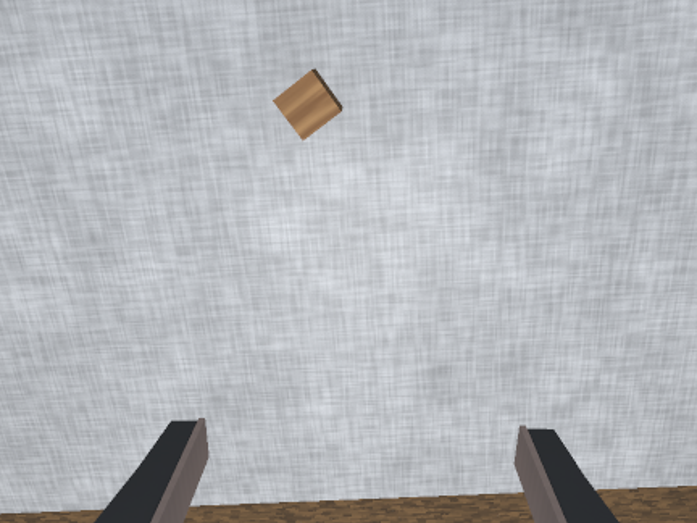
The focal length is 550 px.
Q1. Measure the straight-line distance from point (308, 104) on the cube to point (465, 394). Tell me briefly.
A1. Straight line: 290 mm.

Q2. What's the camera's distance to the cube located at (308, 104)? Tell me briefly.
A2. 375 mm or so.

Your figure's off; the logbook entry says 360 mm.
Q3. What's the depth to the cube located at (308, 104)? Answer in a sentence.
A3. That's 360 mm.

